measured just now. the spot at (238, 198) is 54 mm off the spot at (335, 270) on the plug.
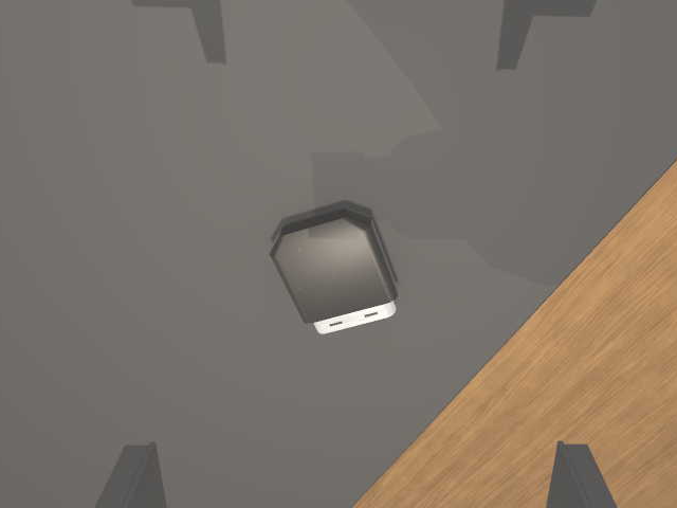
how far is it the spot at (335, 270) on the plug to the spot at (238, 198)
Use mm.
54

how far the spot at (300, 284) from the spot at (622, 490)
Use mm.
2301

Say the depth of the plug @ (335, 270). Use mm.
282

